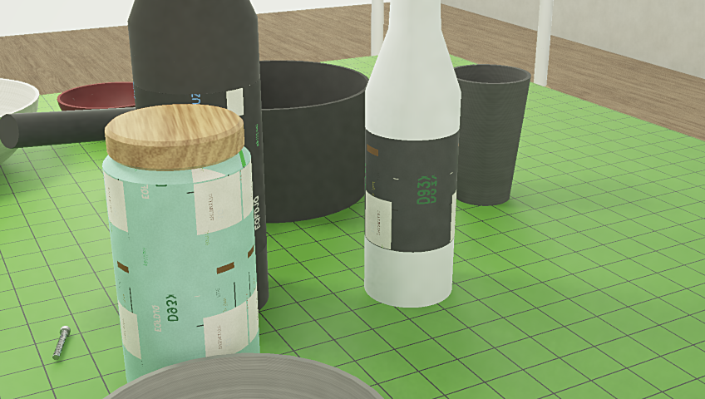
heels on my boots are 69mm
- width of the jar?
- 72mm
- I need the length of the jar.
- 133mm
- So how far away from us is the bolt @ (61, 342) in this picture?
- 523mm
